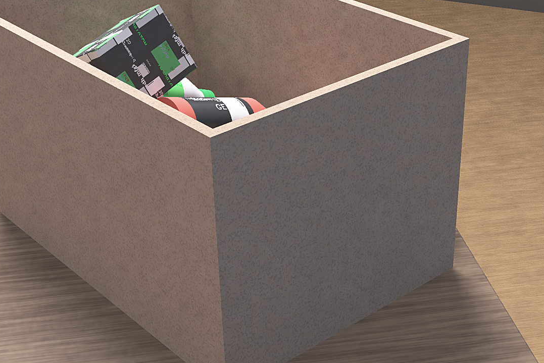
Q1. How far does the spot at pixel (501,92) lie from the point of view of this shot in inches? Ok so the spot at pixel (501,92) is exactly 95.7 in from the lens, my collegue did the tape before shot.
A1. 95.7

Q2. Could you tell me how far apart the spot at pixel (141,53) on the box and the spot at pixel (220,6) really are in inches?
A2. 6.7

